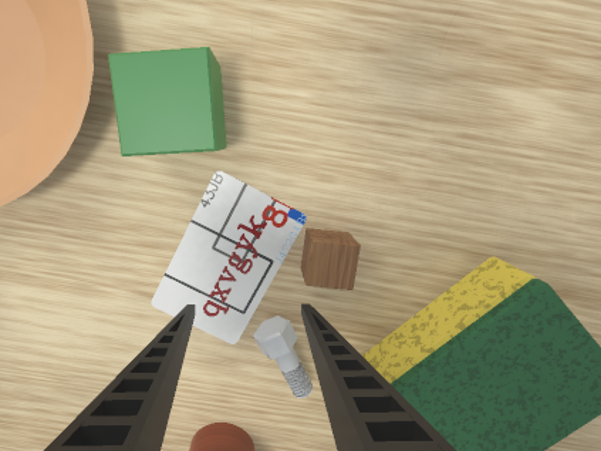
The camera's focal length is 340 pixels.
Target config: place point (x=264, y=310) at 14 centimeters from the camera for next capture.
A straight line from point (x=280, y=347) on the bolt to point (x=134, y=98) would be 14 centimeters long.
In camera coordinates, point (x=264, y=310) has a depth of 19 centimeters.
